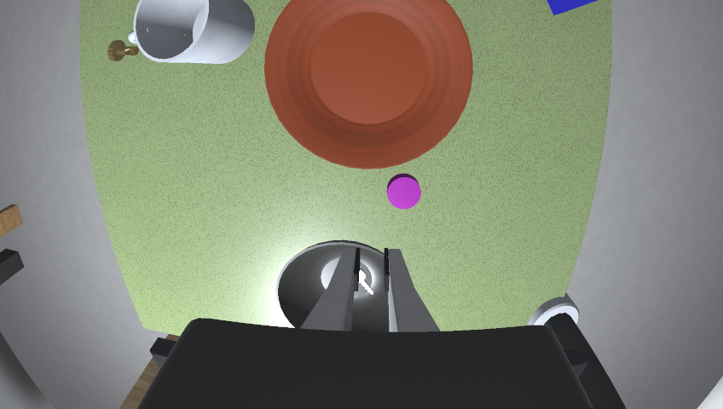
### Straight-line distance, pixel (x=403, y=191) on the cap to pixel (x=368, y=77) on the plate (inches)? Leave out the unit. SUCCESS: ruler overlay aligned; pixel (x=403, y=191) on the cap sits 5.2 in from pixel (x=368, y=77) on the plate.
5.2

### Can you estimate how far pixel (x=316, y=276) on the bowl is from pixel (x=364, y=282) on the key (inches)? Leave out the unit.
2.5

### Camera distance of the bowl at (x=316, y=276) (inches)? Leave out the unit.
16.9

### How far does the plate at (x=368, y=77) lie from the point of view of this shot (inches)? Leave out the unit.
13.2

